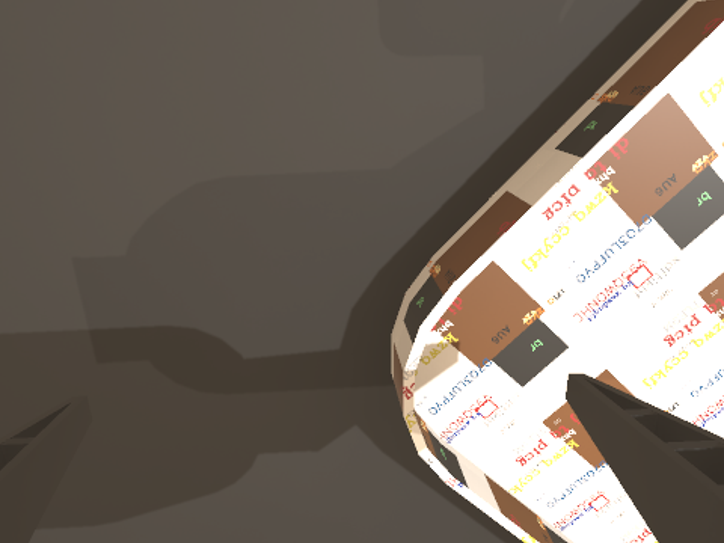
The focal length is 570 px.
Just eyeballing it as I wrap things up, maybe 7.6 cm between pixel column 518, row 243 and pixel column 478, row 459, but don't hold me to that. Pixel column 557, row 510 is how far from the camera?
18 cm
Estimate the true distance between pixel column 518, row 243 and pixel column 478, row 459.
6.7 cm
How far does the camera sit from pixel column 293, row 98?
13.5 cm
